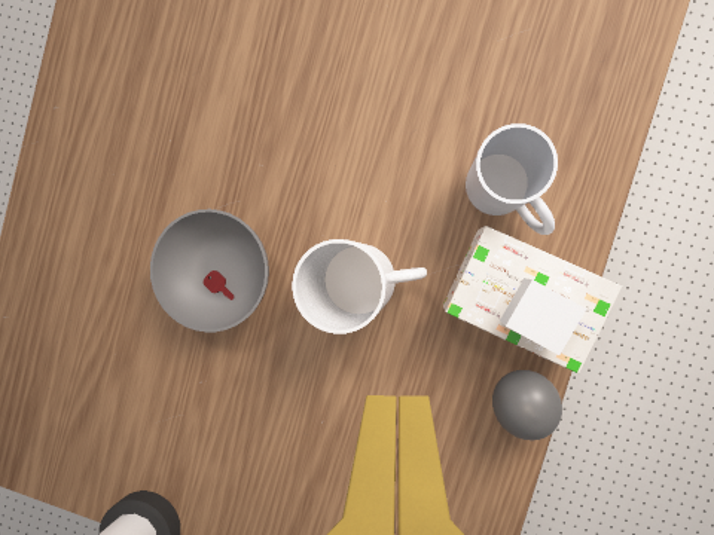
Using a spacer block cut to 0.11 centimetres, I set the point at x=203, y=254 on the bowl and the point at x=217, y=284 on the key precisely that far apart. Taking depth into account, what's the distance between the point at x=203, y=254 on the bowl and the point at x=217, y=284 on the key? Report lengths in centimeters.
About 4 centimetres, going by the photo. Is 0.11 centimetres a typo?

